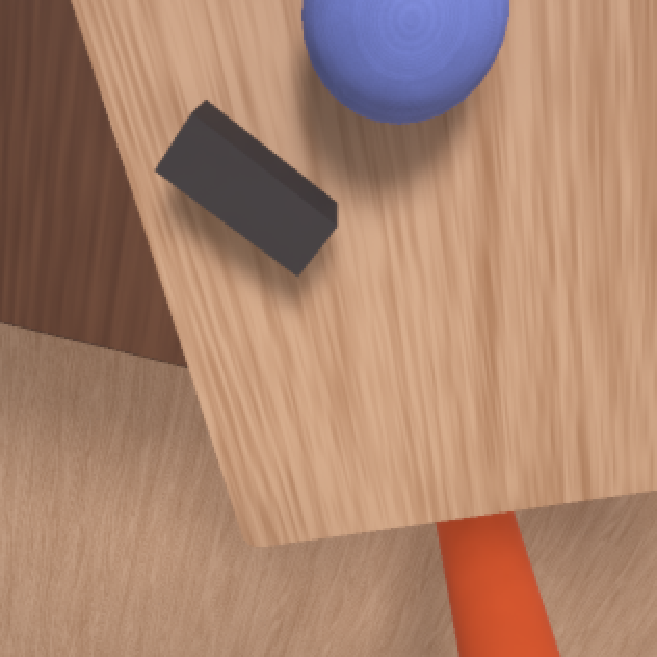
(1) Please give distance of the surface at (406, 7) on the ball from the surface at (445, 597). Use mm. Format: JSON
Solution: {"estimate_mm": 1162}
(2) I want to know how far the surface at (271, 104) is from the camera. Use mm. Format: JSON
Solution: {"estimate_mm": 341}
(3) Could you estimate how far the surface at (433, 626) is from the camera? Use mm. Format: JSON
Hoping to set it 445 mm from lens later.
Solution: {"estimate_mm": 1292}
